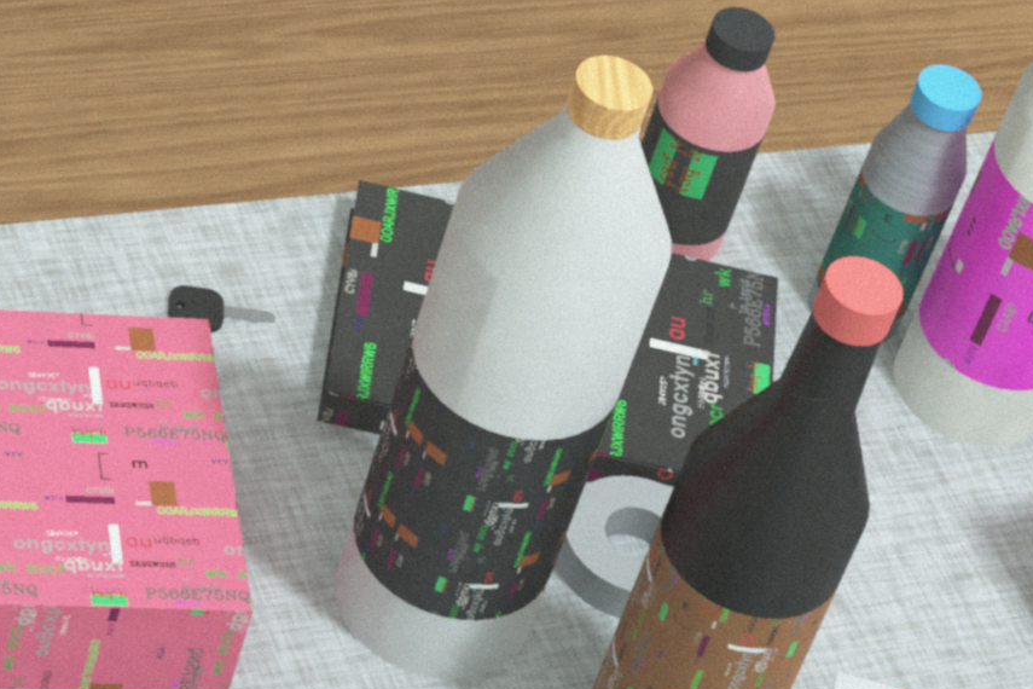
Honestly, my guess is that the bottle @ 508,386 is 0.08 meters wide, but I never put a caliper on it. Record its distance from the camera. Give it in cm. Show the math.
True size ≈ 8.6 cm
Endpoints: (414, 332), (617, 398)
Size in pixels = √((617 − 414)² + (398 − 332)²) = 213 px
Focal length ≈ 4040 px
Depth = focal length × true size ÷ size in pixels = 4040 × 8.6 ÷ 213 = 163.1 cm
